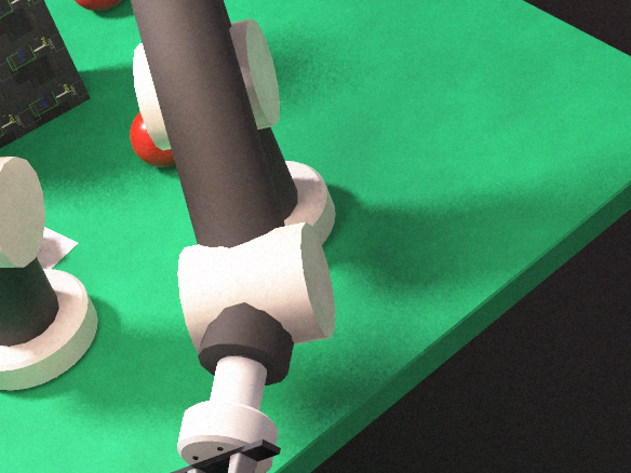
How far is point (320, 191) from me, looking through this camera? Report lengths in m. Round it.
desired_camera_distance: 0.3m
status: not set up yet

2.8

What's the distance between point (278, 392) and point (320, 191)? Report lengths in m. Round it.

0.2

